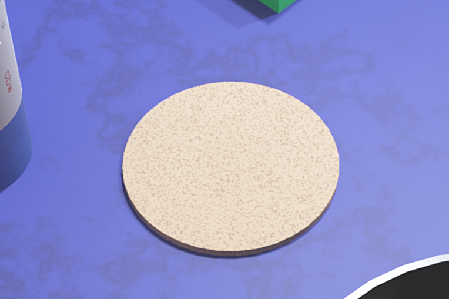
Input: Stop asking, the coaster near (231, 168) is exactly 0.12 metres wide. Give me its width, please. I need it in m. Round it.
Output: 0.12
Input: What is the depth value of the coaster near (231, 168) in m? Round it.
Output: 0.73
